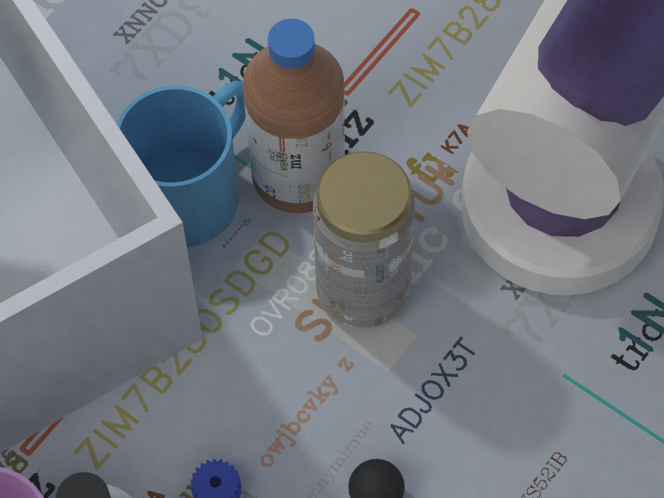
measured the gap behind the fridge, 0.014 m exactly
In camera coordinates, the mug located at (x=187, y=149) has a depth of 1.4 m.
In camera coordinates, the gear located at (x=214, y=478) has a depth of 1.2 m.
